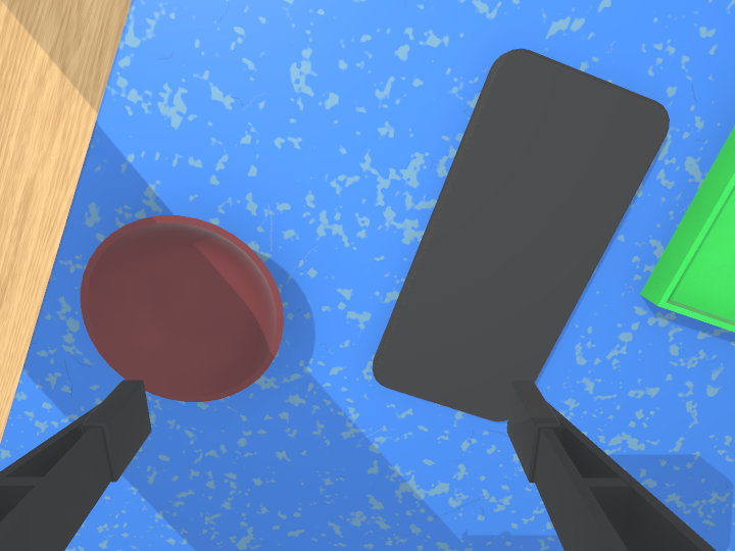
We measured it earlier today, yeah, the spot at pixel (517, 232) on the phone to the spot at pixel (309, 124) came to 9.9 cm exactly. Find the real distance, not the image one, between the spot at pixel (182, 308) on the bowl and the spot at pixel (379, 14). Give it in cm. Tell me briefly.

I get 15.3 cm.

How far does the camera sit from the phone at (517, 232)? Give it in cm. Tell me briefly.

Depth: 20.7 cm.

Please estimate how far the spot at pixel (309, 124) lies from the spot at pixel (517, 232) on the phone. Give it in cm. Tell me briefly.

The stated value is 9.9 cm.

